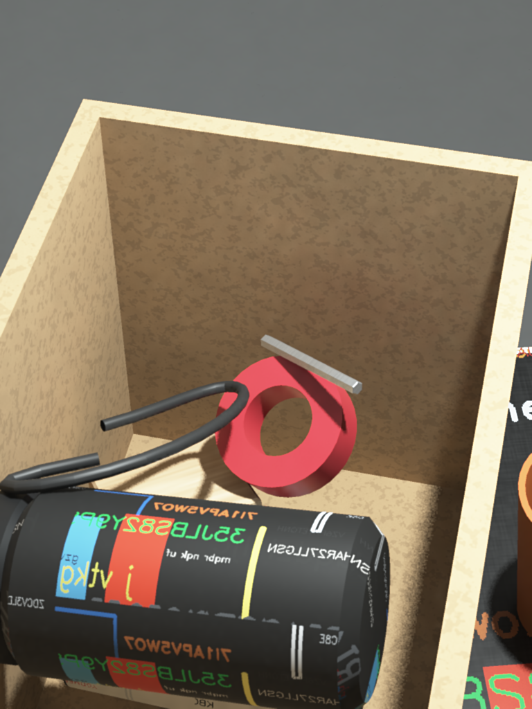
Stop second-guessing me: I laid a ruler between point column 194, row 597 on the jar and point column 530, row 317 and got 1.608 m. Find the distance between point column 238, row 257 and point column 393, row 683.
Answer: Approximately 0.213 m.
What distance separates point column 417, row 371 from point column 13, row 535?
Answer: Approximately 0.261 m.
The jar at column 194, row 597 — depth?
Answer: Approximately 0.536 m.
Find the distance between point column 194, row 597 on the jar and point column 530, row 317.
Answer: 1.608 m.
